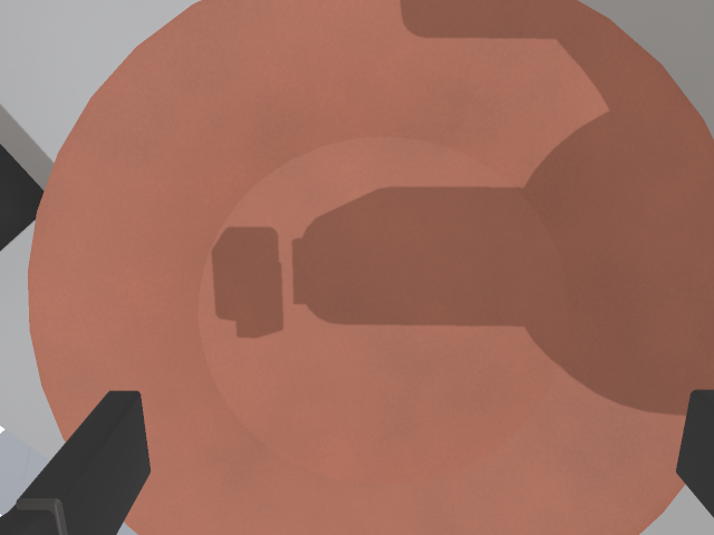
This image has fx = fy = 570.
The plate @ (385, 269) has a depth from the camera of 15.4 cm.
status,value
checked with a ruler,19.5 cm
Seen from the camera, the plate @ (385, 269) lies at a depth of 19.5 cm.
